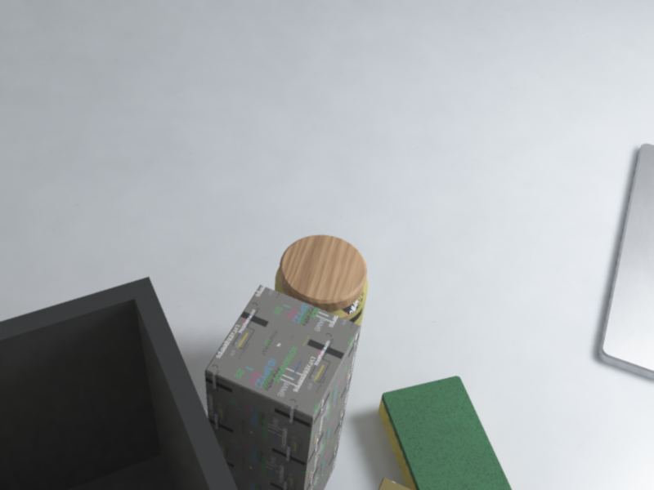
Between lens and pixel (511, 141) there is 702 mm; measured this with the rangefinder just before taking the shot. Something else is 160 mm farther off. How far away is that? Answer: 862 mm
